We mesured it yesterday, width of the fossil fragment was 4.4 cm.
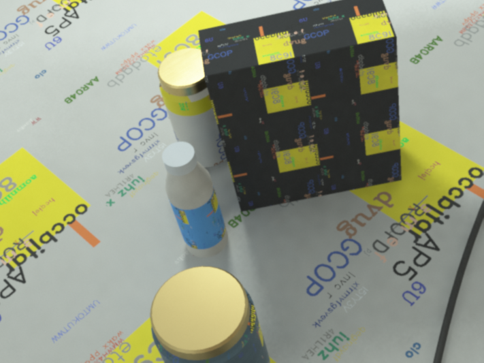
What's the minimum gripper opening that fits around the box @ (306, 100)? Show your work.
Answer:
Depth ≈ 77.6 cm
Opposite edges: (217, 122), (398, 84)
Span in pixels = sqrt((398 - 217)^2 + (122 - 84)^2) = 185 px
Focal length ≈ 850 px
Physical span = depth * span in pixels / focal length = 77.6 * 185 / 850 = 16.9 cm
